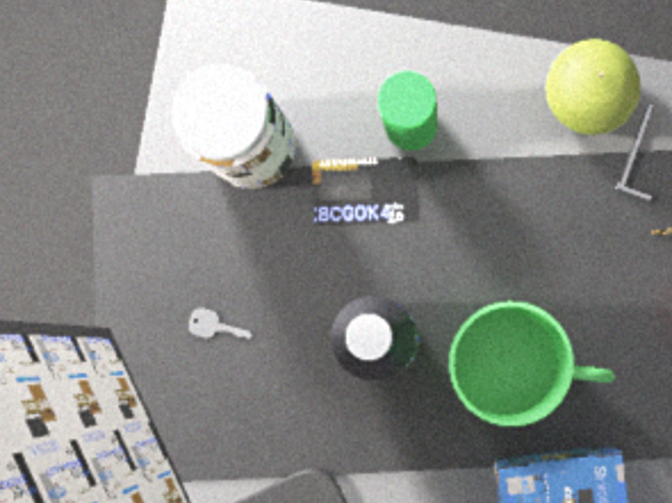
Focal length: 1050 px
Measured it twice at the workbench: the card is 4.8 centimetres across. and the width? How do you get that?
Real span = 4.8 cm (as stated)
There's nothing to calculate: the width is 4.8 cm.
